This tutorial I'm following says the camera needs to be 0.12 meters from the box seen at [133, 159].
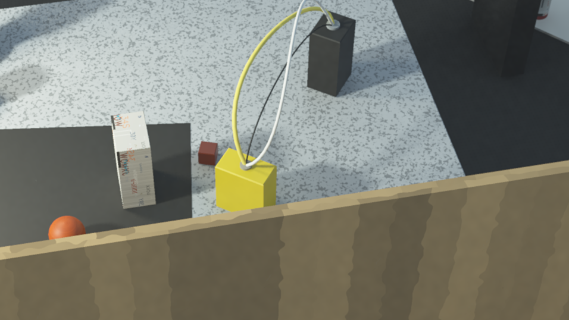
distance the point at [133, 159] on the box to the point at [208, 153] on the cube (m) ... 0.2
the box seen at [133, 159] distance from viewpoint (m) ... 2.14
